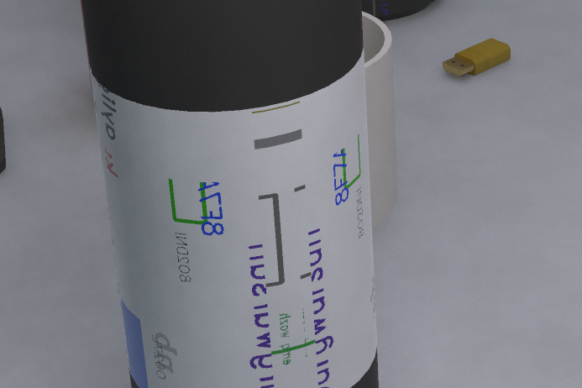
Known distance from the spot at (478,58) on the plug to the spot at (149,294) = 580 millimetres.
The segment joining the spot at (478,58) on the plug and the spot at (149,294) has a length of 580 millimetres.
